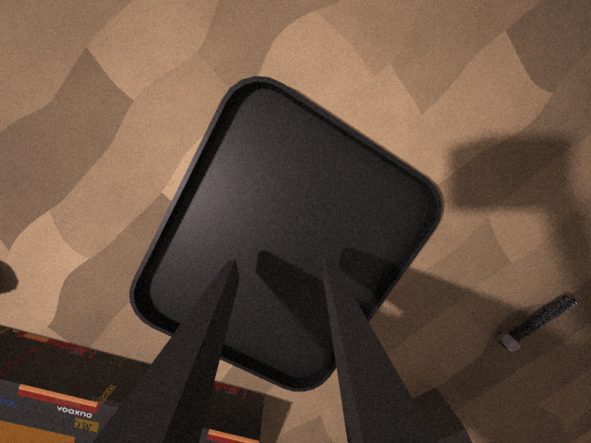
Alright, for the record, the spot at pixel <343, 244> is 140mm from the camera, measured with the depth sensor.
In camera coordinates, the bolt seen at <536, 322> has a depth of 150mm.
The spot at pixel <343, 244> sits 140mm from the camera.
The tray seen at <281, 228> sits 137mm from the camera.
